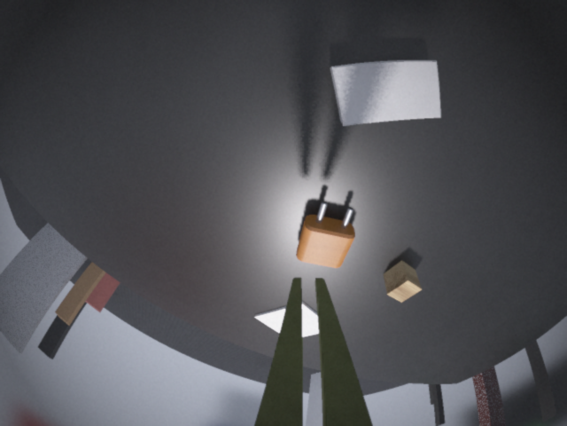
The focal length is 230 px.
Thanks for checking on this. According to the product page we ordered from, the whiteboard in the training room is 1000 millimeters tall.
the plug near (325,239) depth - 157 millimeters
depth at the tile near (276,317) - 261 millimeters
